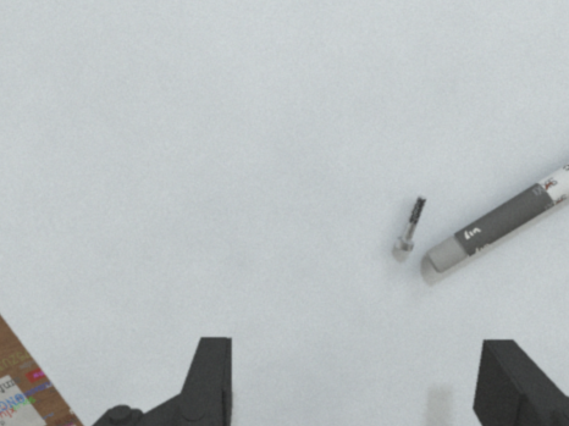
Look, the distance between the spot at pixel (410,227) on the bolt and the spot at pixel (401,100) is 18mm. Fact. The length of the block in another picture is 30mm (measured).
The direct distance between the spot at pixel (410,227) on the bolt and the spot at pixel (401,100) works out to 18mm.
